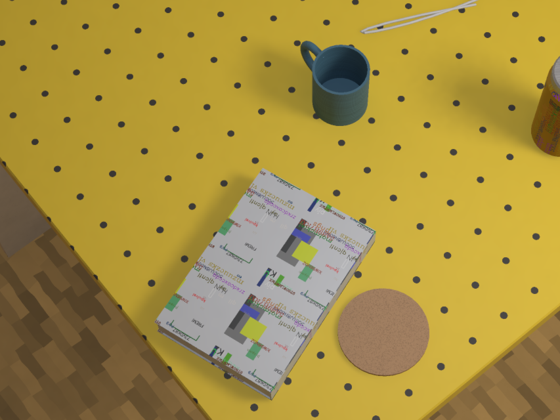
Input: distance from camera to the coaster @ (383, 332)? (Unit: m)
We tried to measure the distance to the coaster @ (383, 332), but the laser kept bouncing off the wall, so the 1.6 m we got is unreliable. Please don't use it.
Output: 1.45
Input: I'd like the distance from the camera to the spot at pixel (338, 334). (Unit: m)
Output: 1.45
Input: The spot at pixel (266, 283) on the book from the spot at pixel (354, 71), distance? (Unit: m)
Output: 0.29
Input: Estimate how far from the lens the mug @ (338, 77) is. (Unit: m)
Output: 1.59
